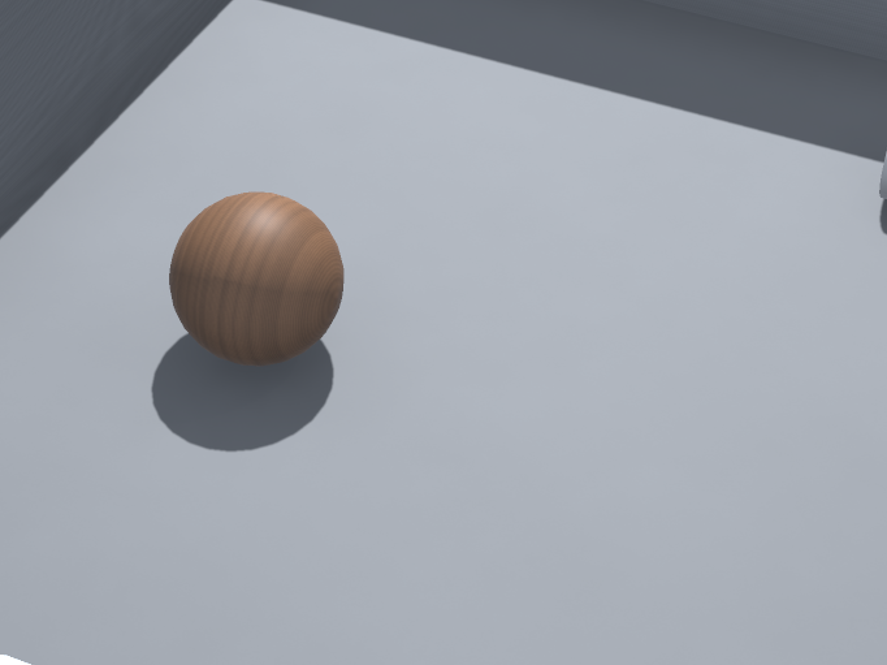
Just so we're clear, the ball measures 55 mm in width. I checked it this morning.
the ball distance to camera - 744 mm.
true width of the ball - 55 mm.
